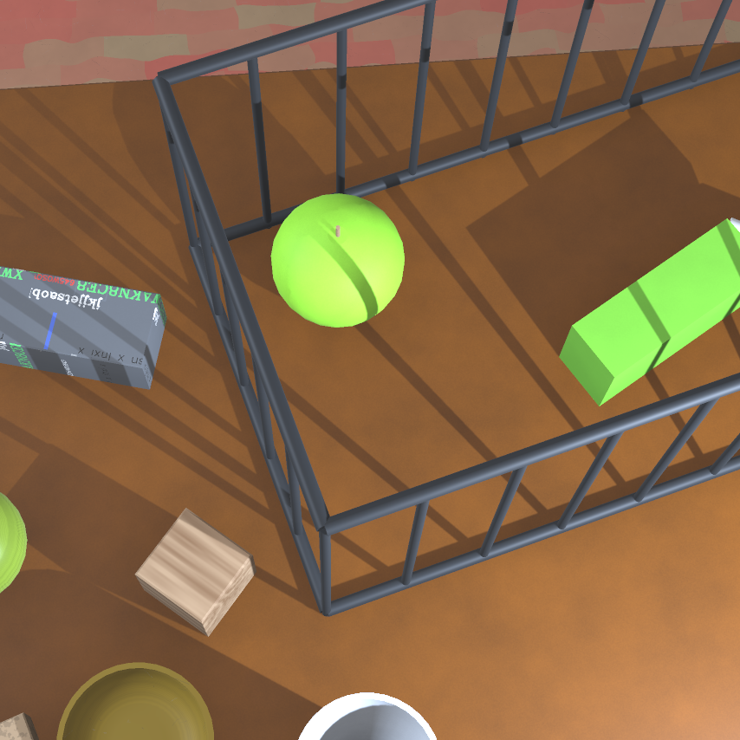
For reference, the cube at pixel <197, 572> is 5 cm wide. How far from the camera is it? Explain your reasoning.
Actual span = 5.0 cm (given)
Endpoints: (158, 543), (235, 599)
Apparent span = √((235 - 158)² + (599 - 543)²) = 95 px
Focal length ≈ 1530 px
Distance from the camera = focal length · actual span / apparent span = 1530 · 5.0 / 95 = 80.5 cm
